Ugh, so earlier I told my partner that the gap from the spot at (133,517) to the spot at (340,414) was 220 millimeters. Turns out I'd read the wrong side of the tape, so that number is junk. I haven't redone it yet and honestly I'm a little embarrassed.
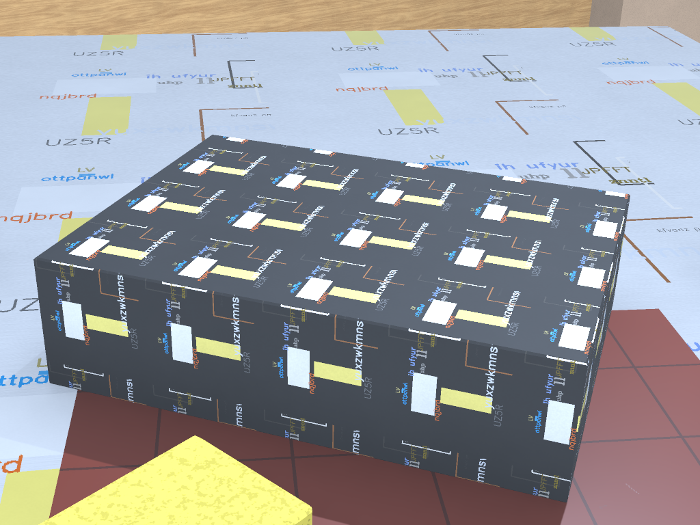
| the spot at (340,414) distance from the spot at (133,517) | 106 millimeters |
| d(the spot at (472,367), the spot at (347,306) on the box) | 53 millimeters |
